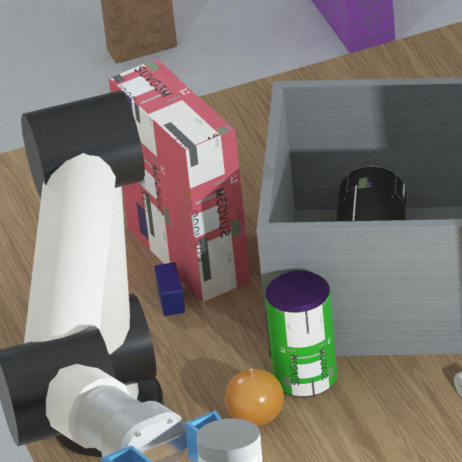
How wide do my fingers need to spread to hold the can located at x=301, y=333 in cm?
about 6cm
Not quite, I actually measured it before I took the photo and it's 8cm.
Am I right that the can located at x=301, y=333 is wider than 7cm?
yes
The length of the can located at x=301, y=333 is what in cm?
about 16cm
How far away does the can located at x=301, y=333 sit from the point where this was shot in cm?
about 459cm
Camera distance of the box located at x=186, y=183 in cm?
about 470cm
